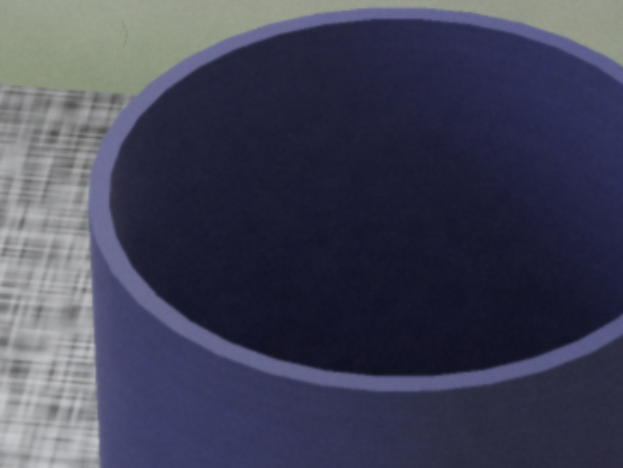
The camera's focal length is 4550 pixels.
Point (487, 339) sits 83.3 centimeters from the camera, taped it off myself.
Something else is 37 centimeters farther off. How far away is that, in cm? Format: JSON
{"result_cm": 120.3}
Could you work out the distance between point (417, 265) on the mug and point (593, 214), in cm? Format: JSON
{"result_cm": 4.1}
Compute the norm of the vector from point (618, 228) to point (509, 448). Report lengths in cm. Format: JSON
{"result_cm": 8.2}
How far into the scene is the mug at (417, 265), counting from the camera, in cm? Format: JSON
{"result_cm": 82.6}
